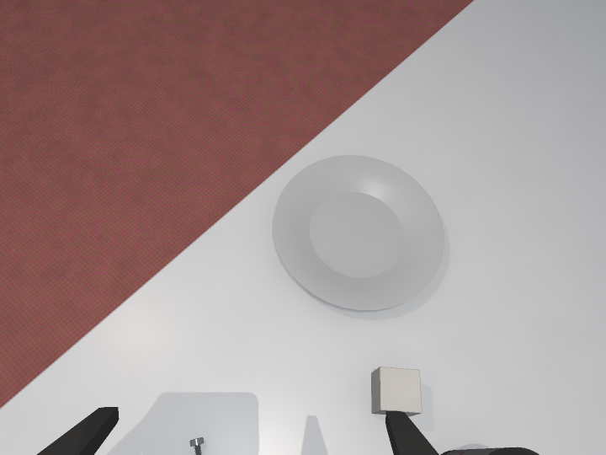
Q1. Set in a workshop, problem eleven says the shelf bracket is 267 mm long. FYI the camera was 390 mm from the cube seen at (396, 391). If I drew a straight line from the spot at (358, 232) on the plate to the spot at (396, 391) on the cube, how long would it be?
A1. I get 169 mm.

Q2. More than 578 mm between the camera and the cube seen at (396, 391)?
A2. no

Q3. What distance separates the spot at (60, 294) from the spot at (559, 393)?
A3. Straight line: 1028 mm.

